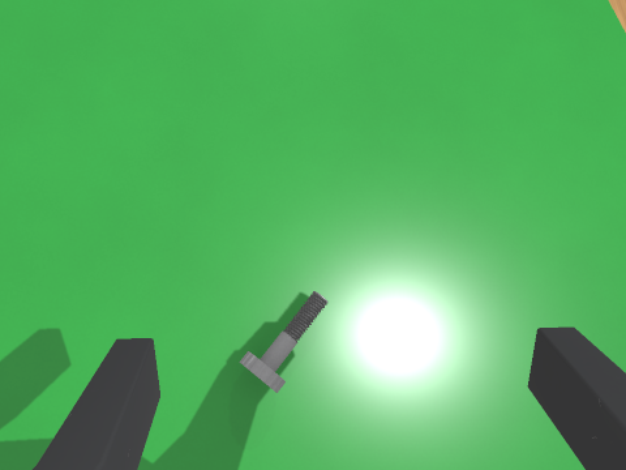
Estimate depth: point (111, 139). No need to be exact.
about 17 cm

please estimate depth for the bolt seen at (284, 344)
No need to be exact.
about 16 cm

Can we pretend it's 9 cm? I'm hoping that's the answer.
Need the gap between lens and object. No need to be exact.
about 16 cm

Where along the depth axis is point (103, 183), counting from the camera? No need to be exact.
about 17 cm

